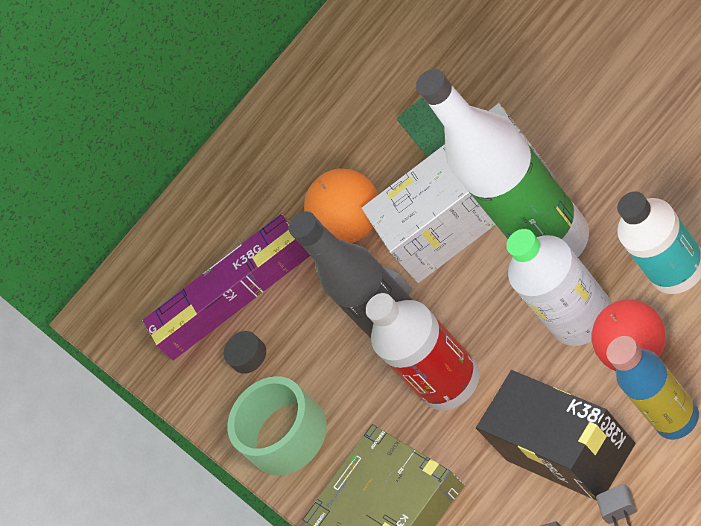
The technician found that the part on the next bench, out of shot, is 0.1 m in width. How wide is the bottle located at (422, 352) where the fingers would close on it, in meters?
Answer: 0.07 m.
